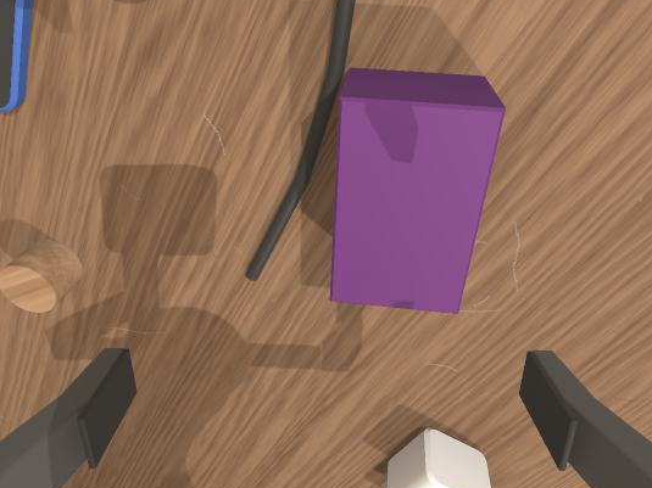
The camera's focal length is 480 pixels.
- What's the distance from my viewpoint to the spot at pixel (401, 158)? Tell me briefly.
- Depth: 15.2 cm.
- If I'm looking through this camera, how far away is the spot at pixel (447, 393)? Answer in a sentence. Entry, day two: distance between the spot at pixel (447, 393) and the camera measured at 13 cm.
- It's 13 cm, as stated.
